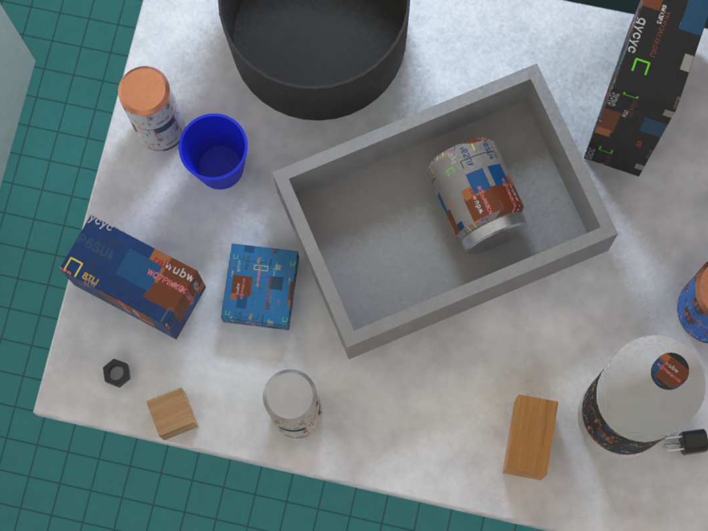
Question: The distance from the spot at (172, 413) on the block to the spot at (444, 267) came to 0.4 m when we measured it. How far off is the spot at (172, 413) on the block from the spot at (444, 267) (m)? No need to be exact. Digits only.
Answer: 0.4

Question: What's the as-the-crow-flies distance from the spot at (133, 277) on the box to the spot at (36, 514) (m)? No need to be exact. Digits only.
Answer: 1

